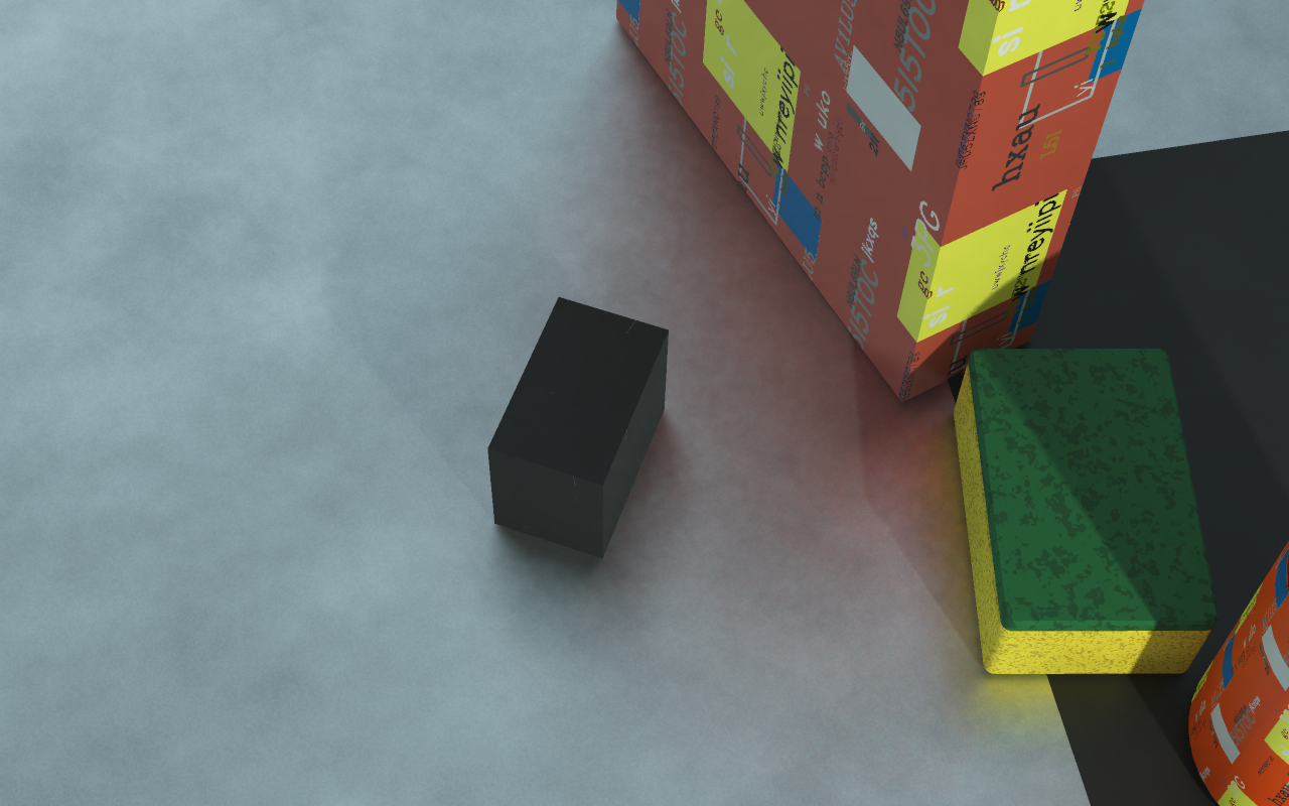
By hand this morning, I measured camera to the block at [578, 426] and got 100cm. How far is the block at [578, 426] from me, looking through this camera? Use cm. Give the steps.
Depth = 100.0 cm, as given
There's nothing to calculate: the depth is 100.0 cm.
